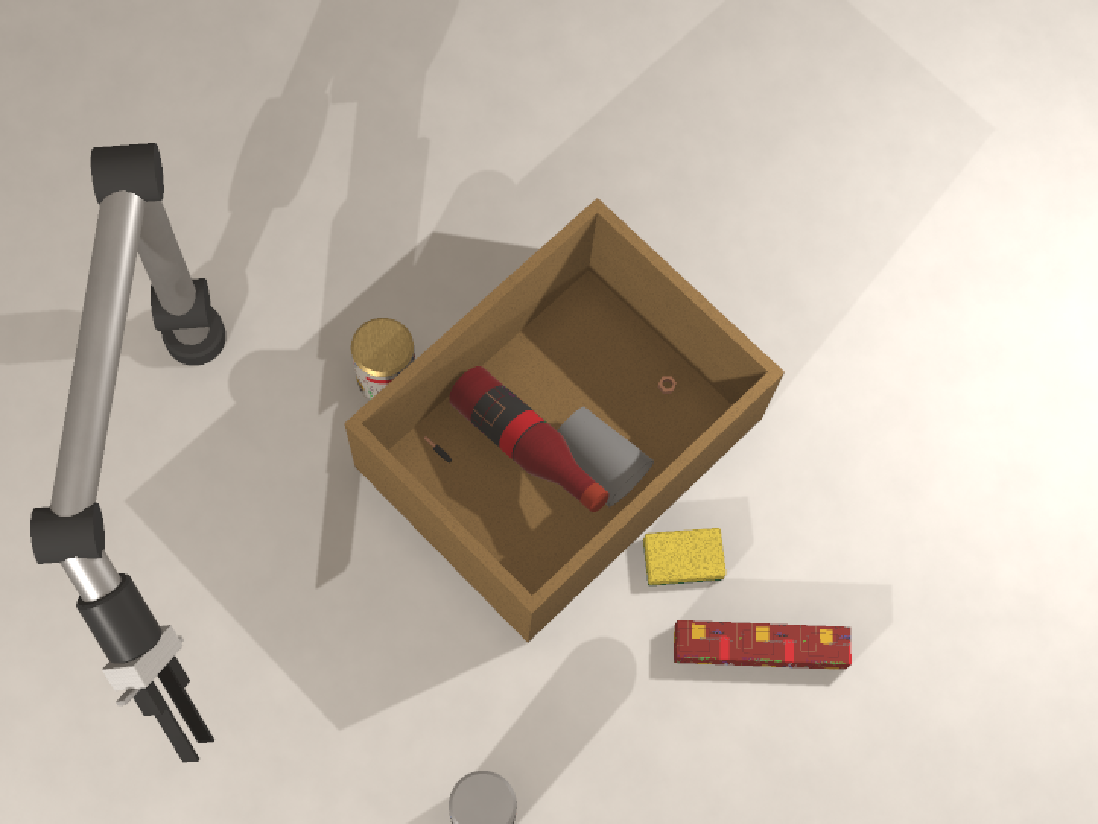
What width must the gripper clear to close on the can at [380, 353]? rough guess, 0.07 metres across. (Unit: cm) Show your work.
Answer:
Distance from the camera ≈ 200.4 cm
Edges: (355, 371), (405, 327)
Size in pixels = √((405 - 355)² + (371 - 327)²) = 67 px
Focal length ≈ 1710 px
True size = distance from the camera × size in pixels / focal length = 200.4 × 67 / 1710 = 7.9 cm
